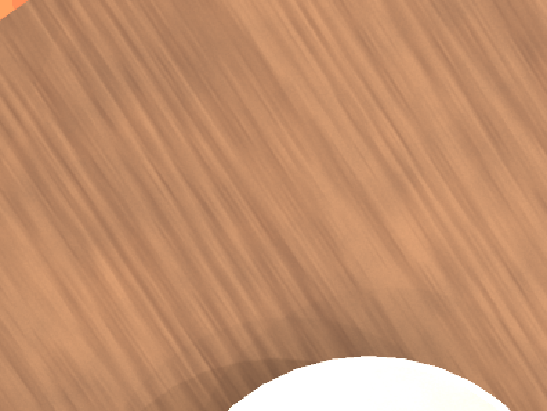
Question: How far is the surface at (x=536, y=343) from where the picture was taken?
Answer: 401 millimetres

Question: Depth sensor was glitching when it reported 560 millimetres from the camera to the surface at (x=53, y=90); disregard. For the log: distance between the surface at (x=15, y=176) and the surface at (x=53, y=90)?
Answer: 36 millimetres

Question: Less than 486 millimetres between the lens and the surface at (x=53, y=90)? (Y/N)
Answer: Y

